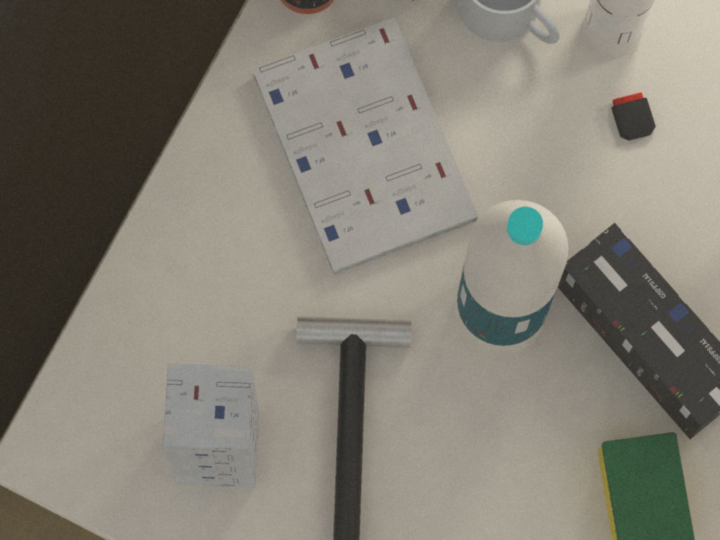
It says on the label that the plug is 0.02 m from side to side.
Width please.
The answer is 0.02 m.
